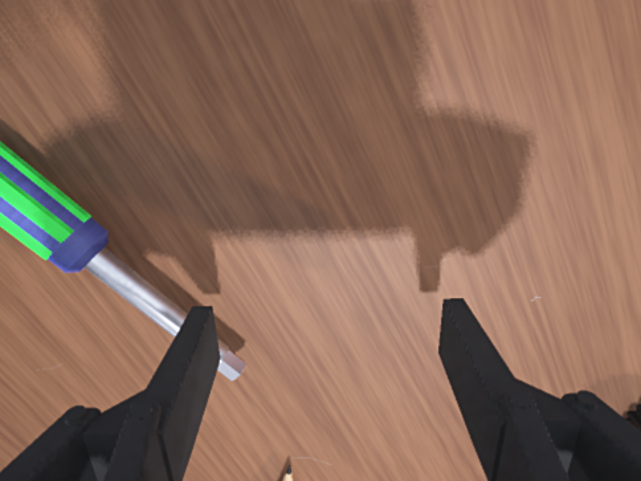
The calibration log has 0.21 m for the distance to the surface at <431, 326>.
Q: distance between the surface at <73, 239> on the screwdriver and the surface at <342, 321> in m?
0.118 m
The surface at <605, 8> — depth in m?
0.152 m
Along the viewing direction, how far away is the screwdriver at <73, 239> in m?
0.171 m
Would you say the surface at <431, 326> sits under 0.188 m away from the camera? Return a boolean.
False
